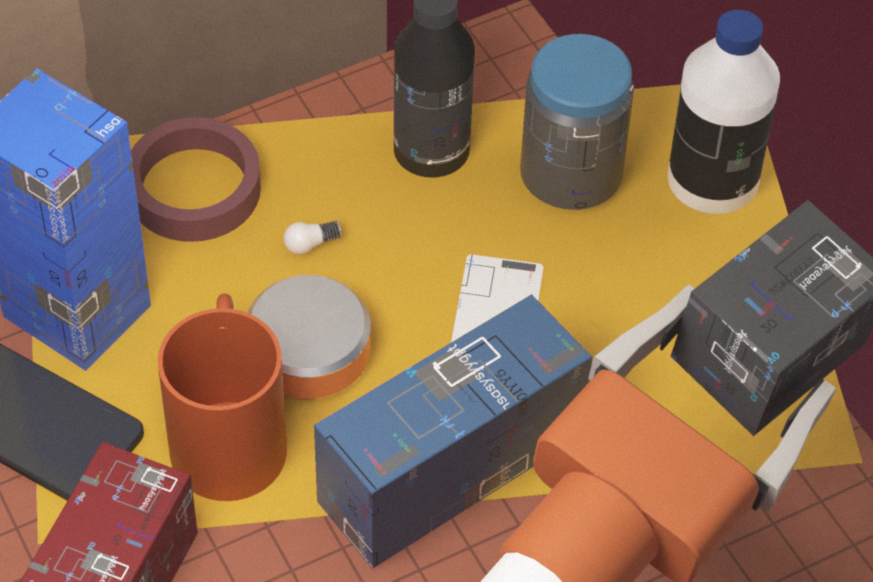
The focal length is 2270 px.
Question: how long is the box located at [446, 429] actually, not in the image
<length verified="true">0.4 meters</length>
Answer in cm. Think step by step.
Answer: Actual size = 40.0 cm (given)
There's nothing to calculate: the length is 40.0 cm.
